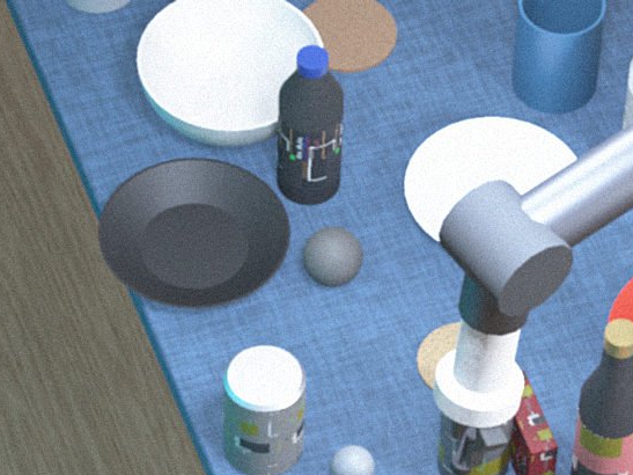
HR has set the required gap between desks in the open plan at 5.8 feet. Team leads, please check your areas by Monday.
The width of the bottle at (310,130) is 0.2 feet.
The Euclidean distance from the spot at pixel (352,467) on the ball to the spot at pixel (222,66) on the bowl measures 1.7 feet.
